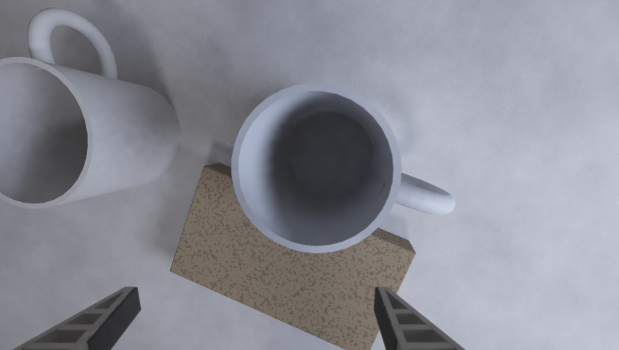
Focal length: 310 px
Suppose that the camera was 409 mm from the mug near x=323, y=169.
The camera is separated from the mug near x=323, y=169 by 409 mm.
